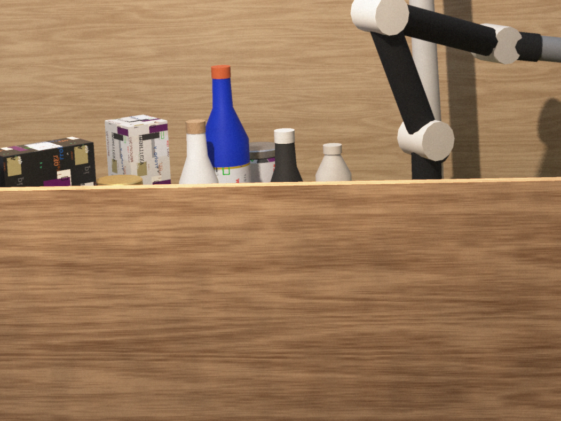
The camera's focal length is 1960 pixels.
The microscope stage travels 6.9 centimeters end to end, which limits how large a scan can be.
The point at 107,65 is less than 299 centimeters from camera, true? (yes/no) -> No
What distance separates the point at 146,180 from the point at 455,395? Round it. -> 83 centimeters
